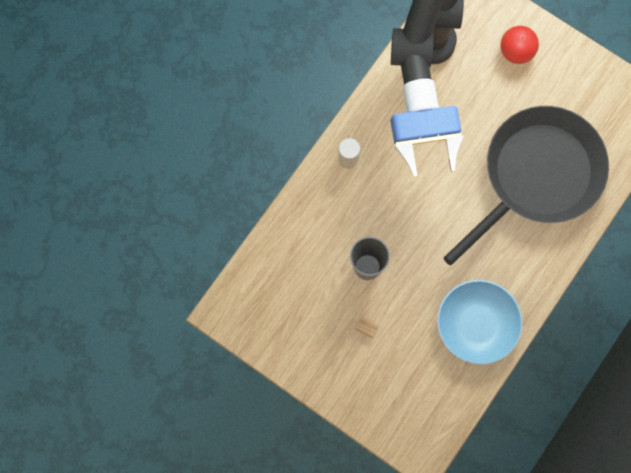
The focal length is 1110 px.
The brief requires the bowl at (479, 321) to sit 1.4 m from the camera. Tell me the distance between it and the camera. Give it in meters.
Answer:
The z-distance from the camera to the bowl at (479, 321) is 2.2 m.
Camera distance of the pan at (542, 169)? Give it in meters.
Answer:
The depth of the pan at (542, 169) is 2.2 m.
